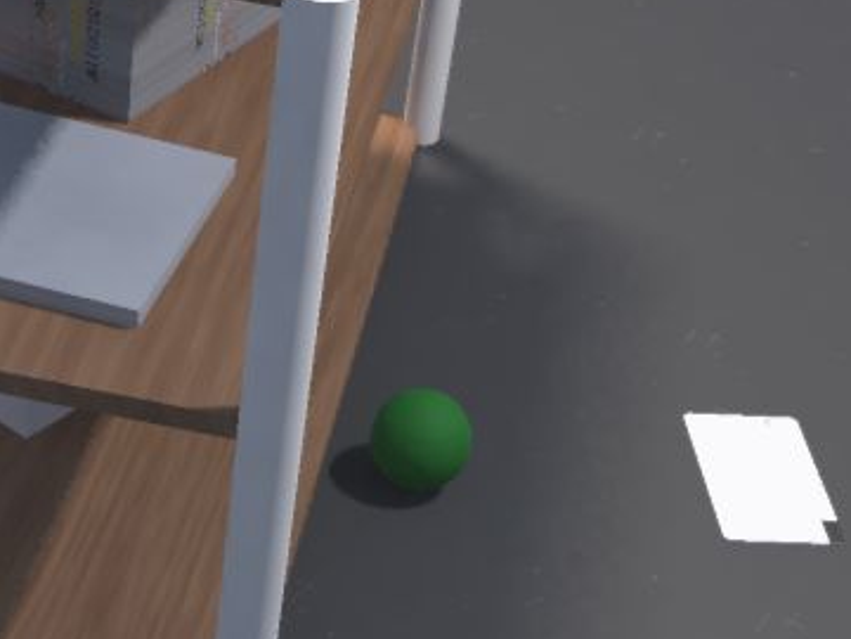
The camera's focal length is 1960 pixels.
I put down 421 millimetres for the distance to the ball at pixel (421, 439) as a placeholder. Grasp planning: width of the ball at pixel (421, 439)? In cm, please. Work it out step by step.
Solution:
Depth ≈ 81.3 cm
Edges: (372, 439), (471, 439)
Size in the image = 471 - 372 = 99 px
True size = depth * size in the image / focal length = 81.3 * 99 / 1960 = 4.1 cm
